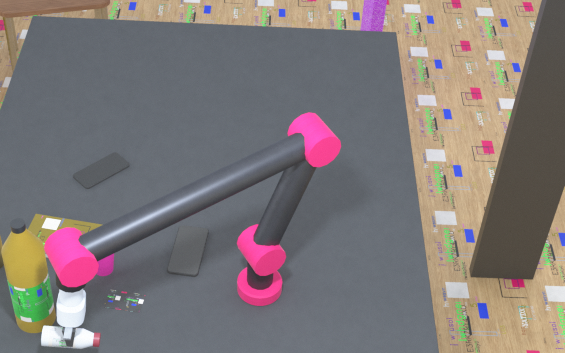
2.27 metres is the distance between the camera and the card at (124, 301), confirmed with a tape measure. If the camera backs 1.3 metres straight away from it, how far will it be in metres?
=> 3.57 metres.
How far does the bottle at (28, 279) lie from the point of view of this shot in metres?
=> 2.07 metres.
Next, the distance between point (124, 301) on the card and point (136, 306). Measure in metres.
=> 0.03 metres.
